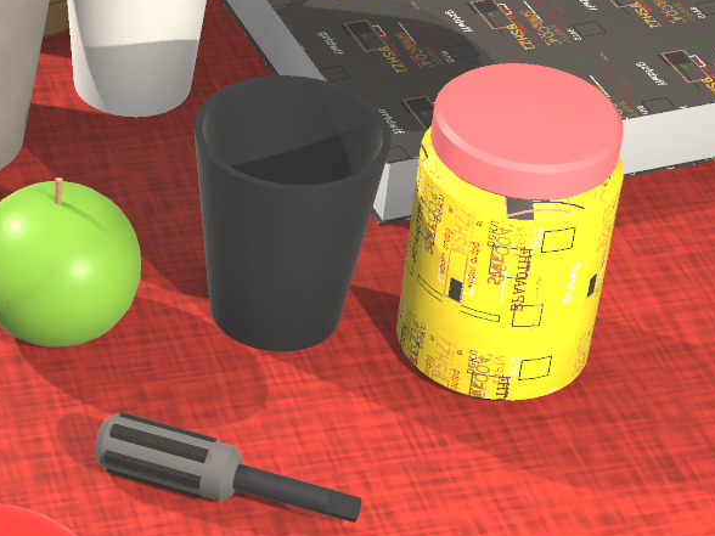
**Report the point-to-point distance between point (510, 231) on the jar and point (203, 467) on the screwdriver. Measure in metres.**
That's roughly 0.13 m.

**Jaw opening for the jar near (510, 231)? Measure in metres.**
0.068 m or so.

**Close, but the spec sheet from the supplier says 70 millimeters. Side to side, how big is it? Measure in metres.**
0.07 m wide.

